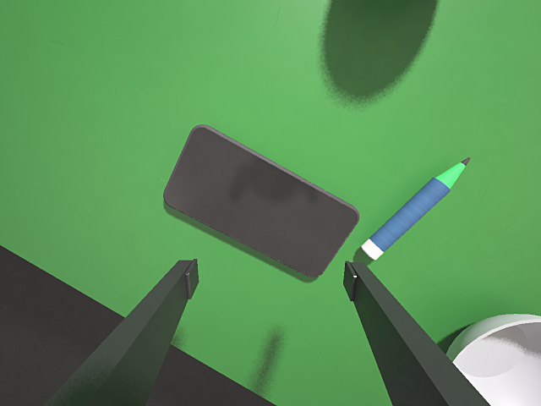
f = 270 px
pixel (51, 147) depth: 0.205 meters.
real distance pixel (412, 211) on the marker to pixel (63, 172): 0.268 meters.
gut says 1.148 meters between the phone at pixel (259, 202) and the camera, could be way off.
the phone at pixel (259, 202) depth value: 0.205 meters.
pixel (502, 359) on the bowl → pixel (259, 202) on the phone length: 0.268 meters.
